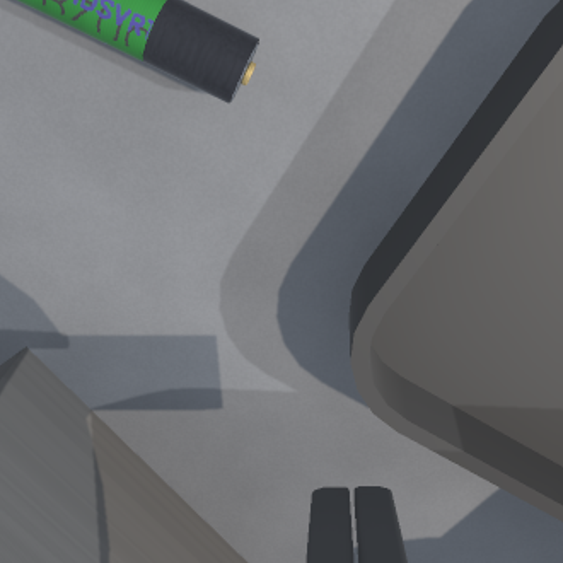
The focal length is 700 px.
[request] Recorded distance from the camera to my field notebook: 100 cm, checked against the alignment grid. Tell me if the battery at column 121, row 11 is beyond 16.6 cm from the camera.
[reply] no
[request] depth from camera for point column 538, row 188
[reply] 14.9 cm
